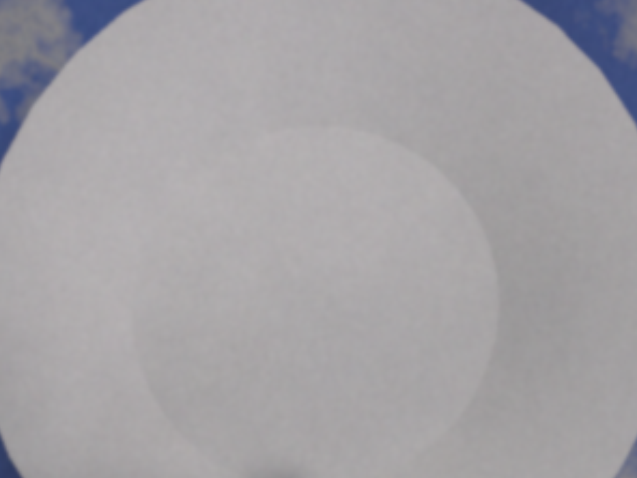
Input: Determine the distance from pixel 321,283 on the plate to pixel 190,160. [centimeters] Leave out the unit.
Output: 4.9
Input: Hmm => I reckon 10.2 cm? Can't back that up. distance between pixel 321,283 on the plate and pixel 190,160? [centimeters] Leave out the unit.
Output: 4.9
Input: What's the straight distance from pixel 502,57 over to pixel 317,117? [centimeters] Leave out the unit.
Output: 4.7
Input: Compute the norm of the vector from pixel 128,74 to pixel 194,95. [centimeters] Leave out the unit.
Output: 1.7
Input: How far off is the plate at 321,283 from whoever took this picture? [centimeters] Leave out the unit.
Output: 15.8
